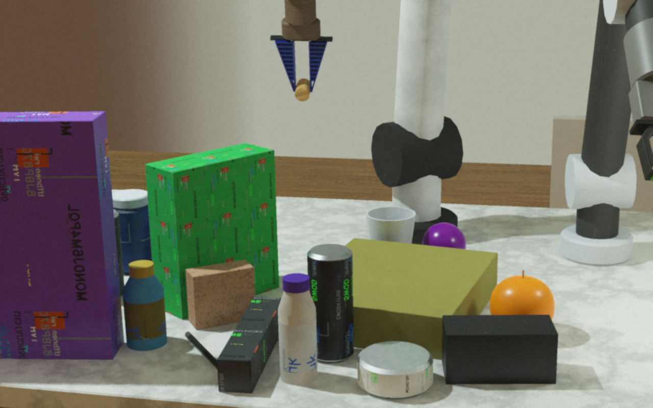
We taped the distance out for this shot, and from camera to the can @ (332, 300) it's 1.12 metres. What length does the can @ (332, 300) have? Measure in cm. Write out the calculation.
Distance from the camera = 112.0 cm (as stated)
Opposite edges: (329, 243), (332, 362)
Size in pixels = √((332 - 329)² + (362 - 243)²) = 119 px
Focal length ≈ 1040 px
Actual size = distance from the camera · size in pixels / focal length = 112.0 · 119 / 1040 = 12.8 cm
